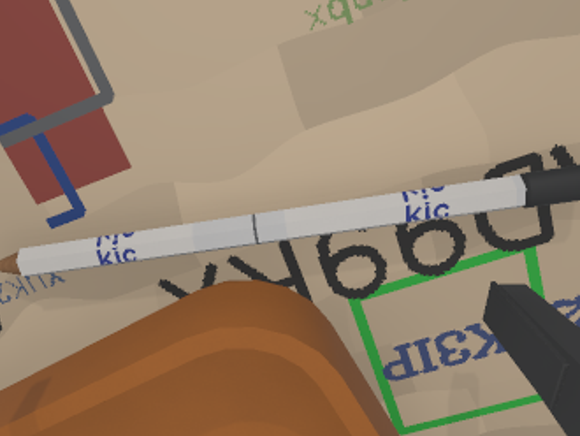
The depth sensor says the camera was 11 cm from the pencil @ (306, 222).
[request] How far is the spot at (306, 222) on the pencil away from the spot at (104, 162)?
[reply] 4.5 cm
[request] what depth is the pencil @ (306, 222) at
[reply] 11 cm
